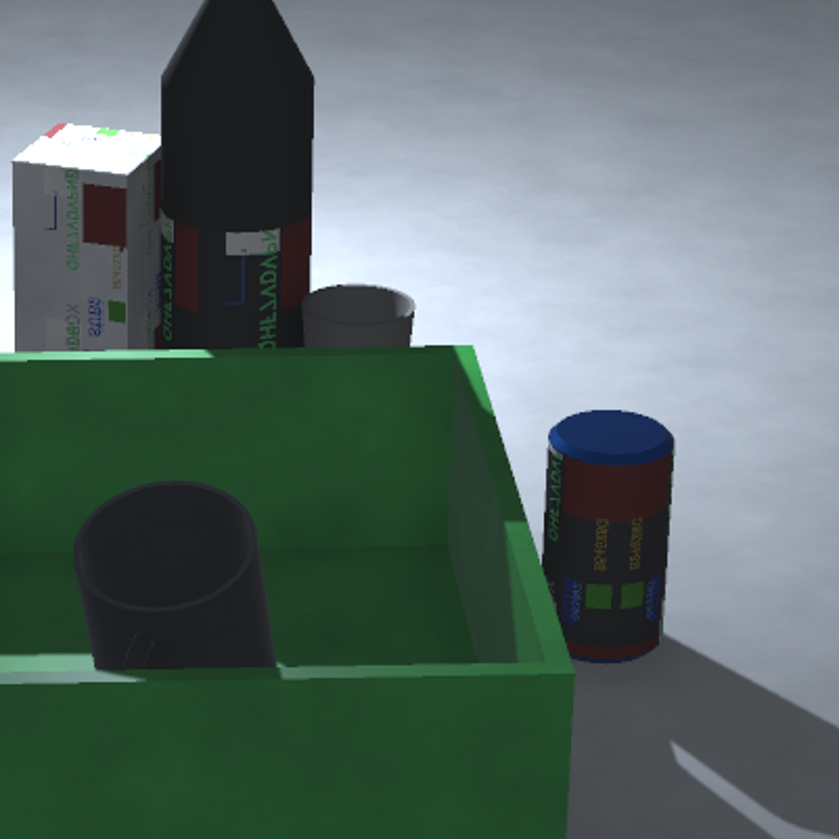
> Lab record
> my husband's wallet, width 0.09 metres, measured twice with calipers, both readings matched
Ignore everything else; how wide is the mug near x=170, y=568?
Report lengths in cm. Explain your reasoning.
Depth ≈ 179.2 cm
Endpoints: (81, 594), (261, 567)
Span in pixels = √((261 - 81)² + (594 - 567)²) = 182 px
Focal length ≈ 3810 px
Physical span = depth · span in pixels / focal length = 179.2 · 182 / 3810 = 8.6 cm
